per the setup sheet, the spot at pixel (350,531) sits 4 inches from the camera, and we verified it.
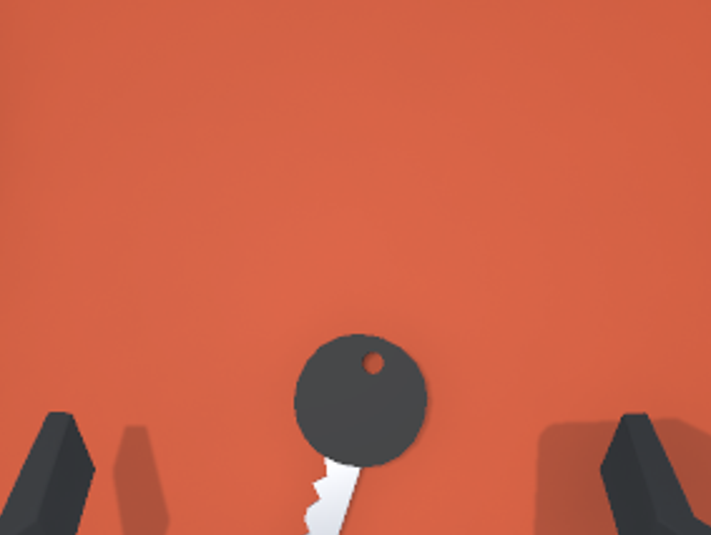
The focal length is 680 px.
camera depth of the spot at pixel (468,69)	4.4 inches
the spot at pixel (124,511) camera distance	4.2 inches
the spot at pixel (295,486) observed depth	4.1 inches
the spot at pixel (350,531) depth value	4 inches
